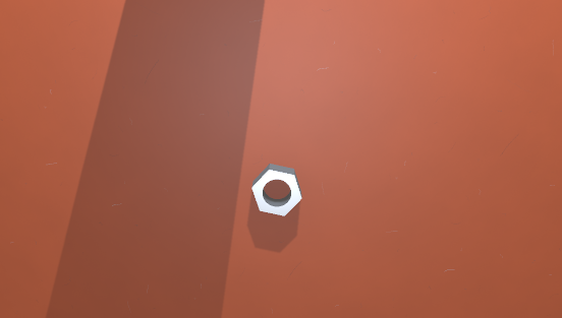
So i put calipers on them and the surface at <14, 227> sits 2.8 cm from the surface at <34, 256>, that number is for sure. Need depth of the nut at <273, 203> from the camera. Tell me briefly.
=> The depth is 39.6 cm.
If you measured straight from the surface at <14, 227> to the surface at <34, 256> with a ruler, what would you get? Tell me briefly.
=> The answer is 2.8 cm.
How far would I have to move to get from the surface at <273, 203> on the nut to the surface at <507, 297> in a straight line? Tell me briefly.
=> Straight line: 20.4 cm.
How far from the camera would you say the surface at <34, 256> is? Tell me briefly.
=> The depth is 42.2 cm.
